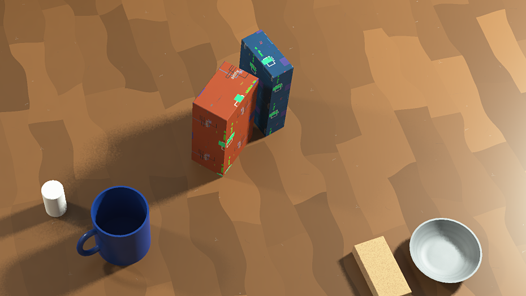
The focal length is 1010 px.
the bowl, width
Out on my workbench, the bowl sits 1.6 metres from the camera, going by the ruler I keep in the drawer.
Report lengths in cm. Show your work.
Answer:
Depth ≈ 160.0 cm (your figure)
Opposite edges: (410, 250), (481, 250)
Size in pixels = 481 - 410 = 71 px
True size = depth · size in pixels / focal length = 160.0 · 71 / 1010 = 11.2 cm
